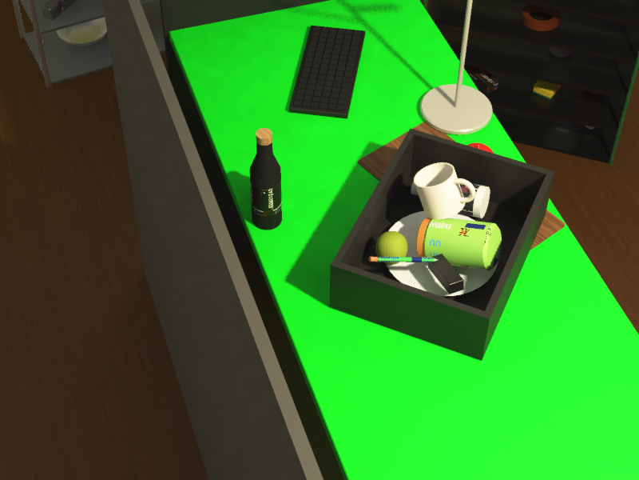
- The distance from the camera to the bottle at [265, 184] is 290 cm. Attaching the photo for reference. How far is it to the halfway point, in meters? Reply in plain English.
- That comes to 1.45 m.
